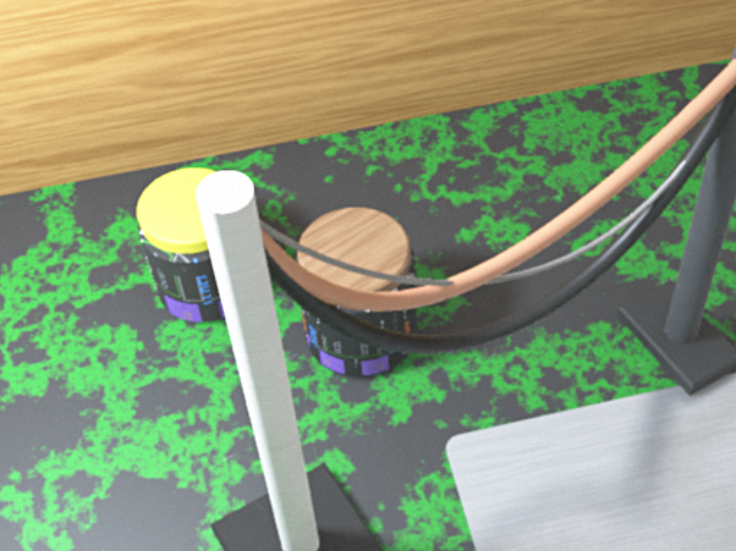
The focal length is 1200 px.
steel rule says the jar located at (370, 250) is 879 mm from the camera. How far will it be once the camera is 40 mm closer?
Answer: 839 mm
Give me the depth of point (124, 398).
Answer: 939 mm
